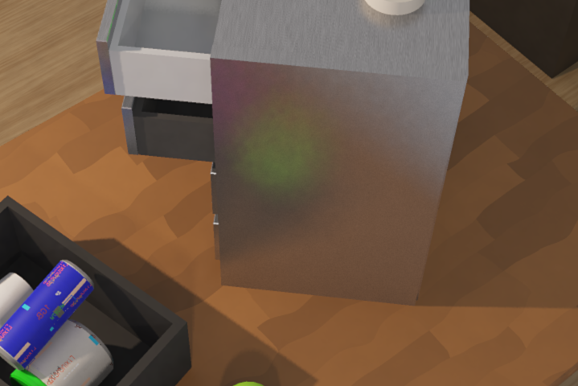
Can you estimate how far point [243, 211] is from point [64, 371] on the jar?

0.28 m

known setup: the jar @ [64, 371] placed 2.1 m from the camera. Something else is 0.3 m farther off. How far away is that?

2.4 m

